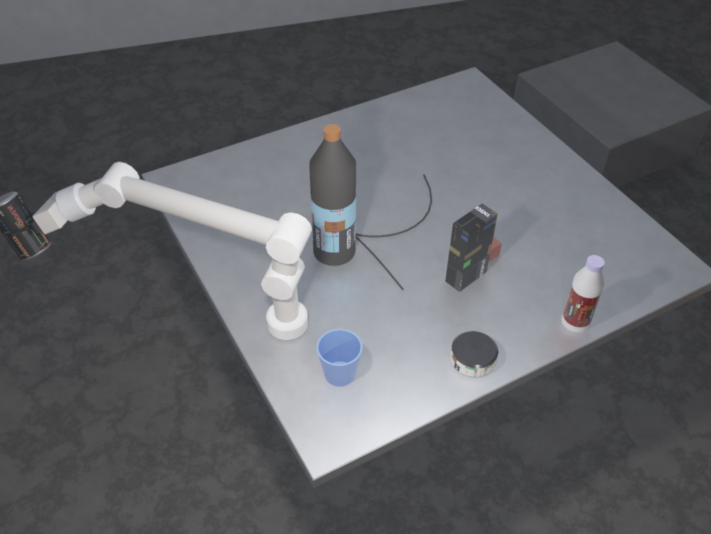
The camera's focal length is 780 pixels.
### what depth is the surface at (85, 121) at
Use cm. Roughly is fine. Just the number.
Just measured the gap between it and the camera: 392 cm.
392

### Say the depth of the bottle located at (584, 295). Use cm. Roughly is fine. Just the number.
182

